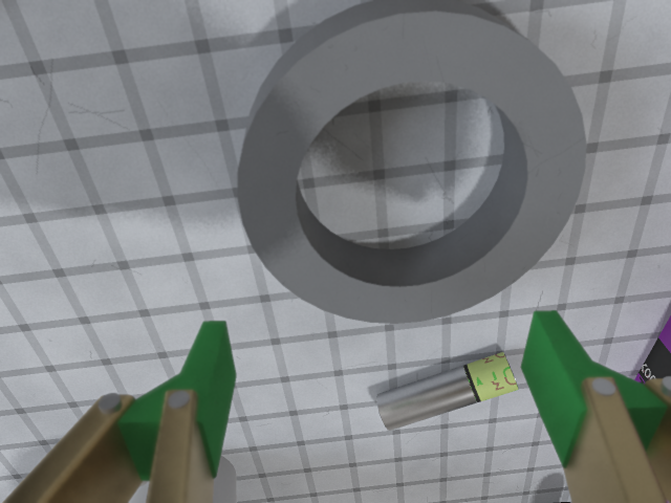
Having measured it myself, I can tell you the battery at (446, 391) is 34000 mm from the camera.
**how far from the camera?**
That 34000 mm doesn't fit this picture. I'd estimate 246 mm.

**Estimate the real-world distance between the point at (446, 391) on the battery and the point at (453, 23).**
165 mm

